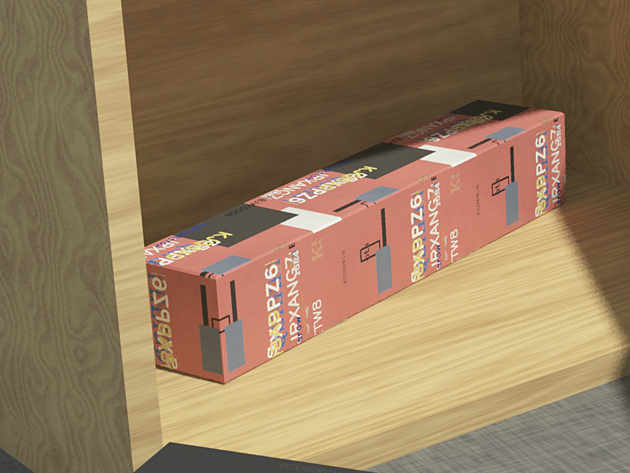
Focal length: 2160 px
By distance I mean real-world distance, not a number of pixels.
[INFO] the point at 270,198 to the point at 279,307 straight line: 6 centimetres
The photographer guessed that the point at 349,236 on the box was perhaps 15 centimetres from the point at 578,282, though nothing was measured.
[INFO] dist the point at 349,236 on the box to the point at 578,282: 9 centimetres
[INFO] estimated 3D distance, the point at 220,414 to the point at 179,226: 16 centimetres
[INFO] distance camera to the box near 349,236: 74 centimetres
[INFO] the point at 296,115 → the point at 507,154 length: 9 centimetres
